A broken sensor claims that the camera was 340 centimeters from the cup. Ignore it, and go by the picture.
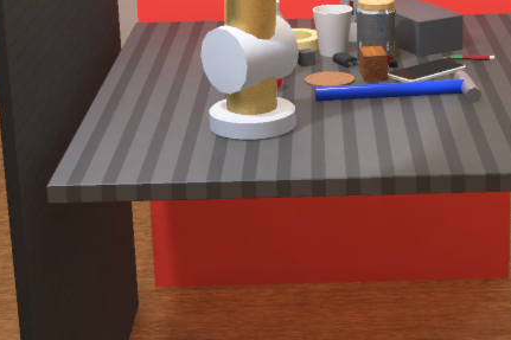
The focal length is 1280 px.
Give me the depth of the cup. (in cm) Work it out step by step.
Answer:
True size ≈ 6.3 cm
Edge pixels: (317, 30), (349, 30)
Size in the image = 349 - 317 = 32 px
Distance from the camera = focal length × true size / size in the image = 1280 × 6.3 / 32 = 252.0 cm
